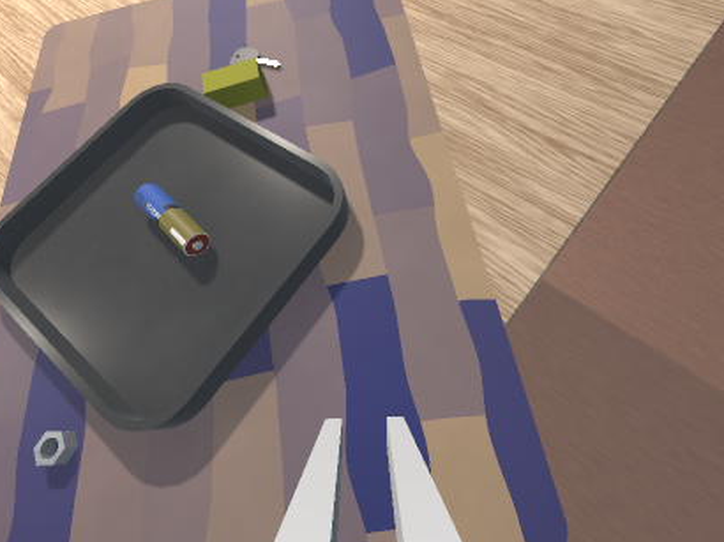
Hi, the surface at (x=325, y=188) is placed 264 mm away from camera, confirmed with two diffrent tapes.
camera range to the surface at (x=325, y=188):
264 mm
